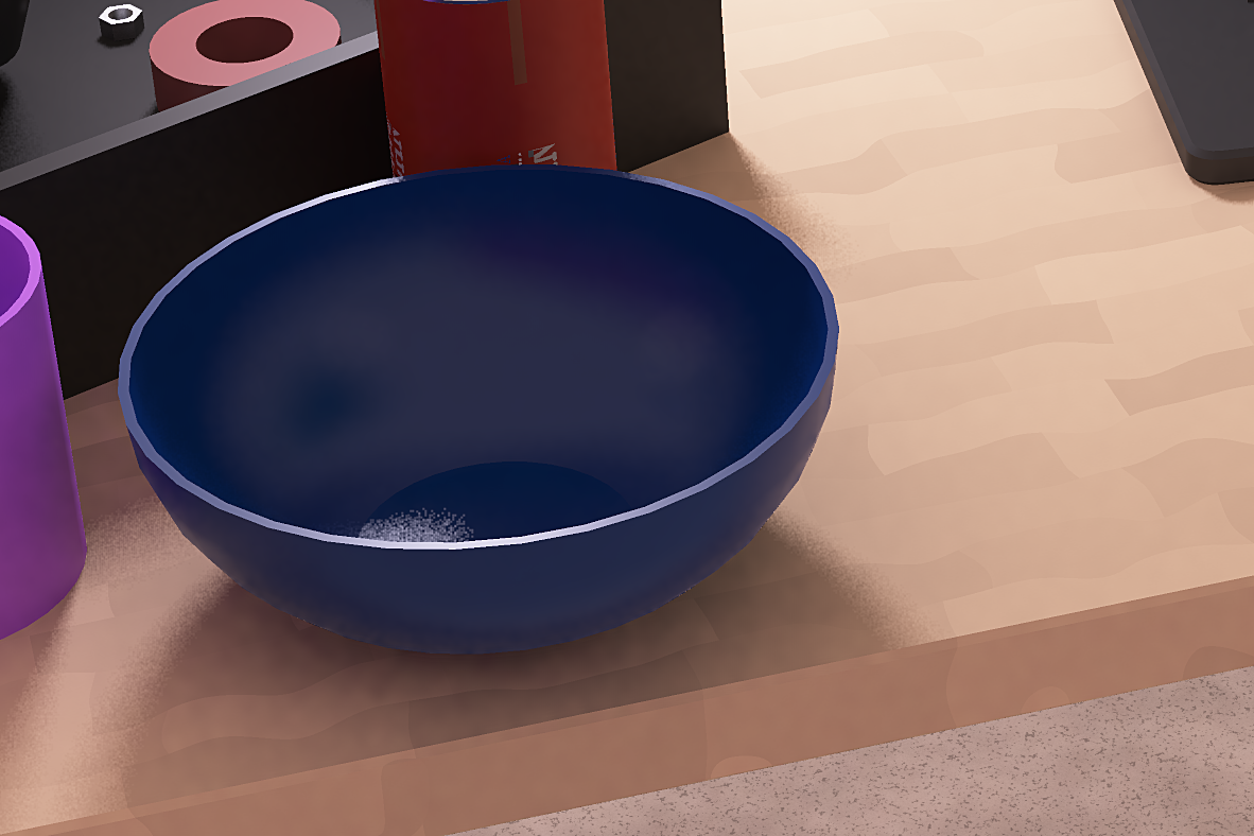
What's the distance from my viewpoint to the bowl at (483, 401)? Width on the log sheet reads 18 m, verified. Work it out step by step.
18 m can't be right, so I'll go by the picture.
Real span ≈ 18.4 cm
Edge pixels: (132, 441), (833, 378)
Span in the image = √((833 - 132)² + (441 - 378)²) = 704 px
Focal length ≈ 4400 px
Distance = focal length × real span / span in the image = 4400 × 18.4 / 704 = 115.0 cm
